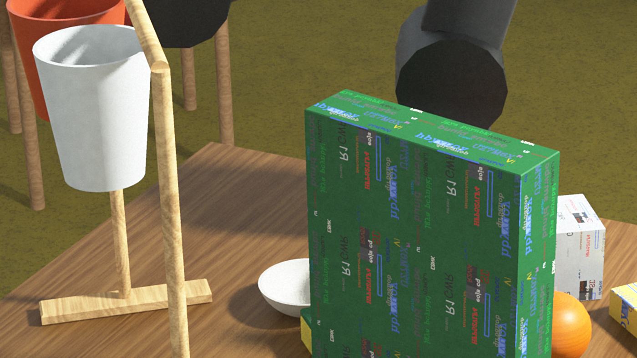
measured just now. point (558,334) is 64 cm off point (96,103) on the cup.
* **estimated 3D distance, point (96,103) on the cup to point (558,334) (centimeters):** 64
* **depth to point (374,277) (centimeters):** 163.6
